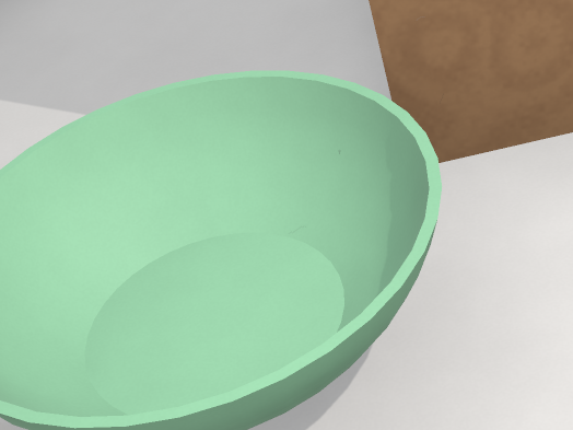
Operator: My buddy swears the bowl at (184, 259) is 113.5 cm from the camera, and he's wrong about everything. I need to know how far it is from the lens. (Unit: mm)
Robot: 353 mm
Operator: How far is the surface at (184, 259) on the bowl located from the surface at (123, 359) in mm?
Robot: 38 mm
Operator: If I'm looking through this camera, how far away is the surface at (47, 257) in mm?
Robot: 348 mm
